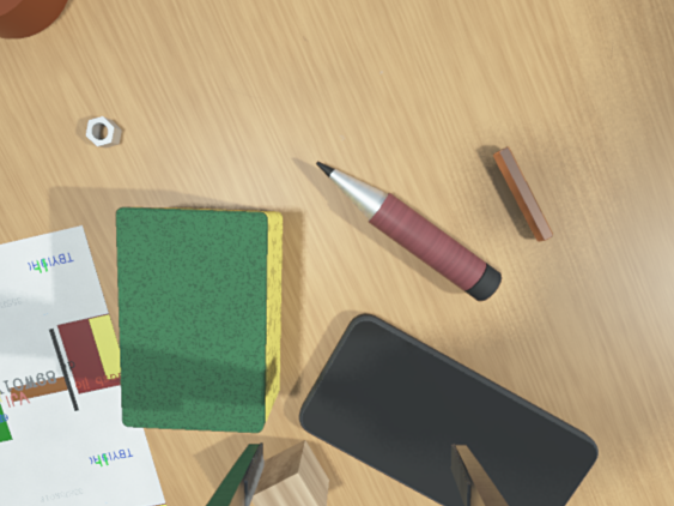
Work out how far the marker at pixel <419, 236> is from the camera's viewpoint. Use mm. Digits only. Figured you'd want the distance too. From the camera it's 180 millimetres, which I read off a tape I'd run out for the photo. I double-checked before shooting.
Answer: 180
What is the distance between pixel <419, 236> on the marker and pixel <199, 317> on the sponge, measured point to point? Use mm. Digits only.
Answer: 105
